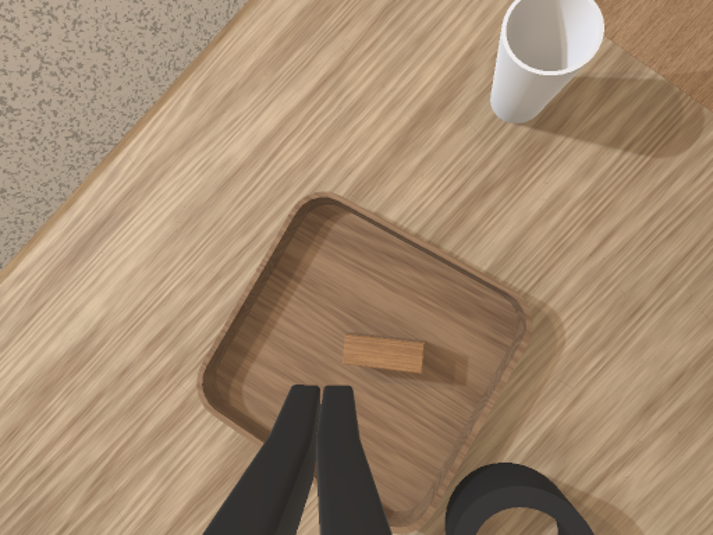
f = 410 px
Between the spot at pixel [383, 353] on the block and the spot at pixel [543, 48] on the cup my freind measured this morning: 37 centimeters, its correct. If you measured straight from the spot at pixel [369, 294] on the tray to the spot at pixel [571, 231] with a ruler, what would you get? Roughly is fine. I get 24 centimeters.
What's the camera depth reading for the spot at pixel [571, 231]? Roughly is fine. That's 47 centimeters.
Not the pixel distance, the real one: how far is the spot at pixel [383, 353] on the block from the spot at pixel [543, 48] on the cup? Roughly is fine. No need to estimate: it's 37 centimeters.
